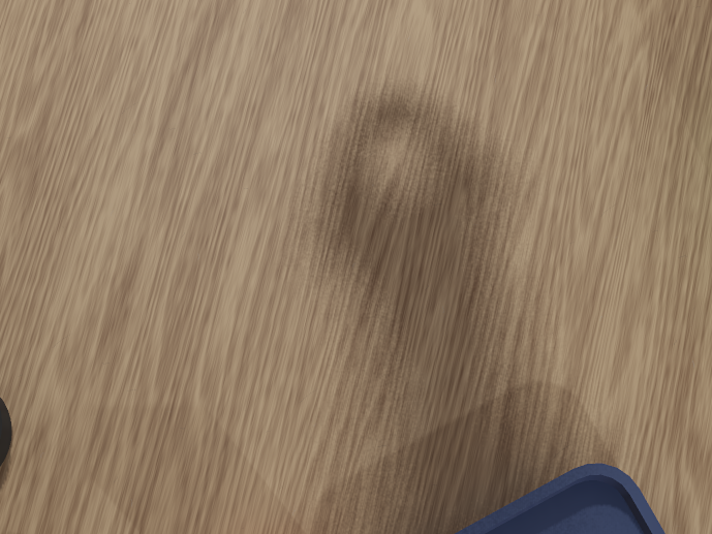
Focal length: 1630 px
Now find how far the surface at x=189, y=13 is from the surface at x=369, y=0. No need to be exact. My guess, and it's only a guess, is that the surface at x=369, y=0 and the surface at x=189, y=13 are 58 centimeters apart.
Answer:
13 centimeters
